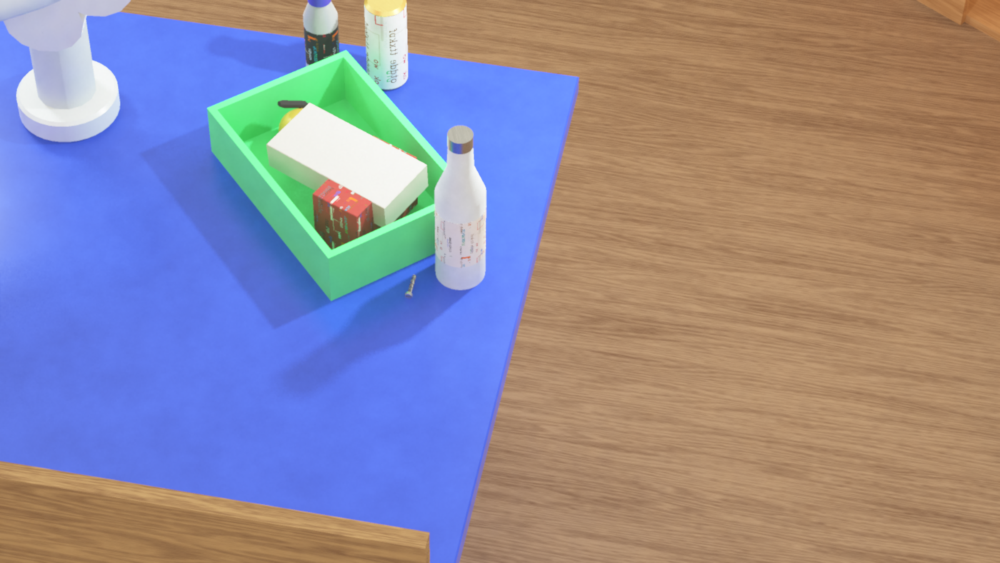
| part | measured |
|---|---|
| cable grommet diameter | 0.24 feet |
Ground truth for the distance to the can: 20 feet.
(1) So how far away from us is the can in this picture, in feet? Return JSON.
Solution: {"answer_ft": 20}
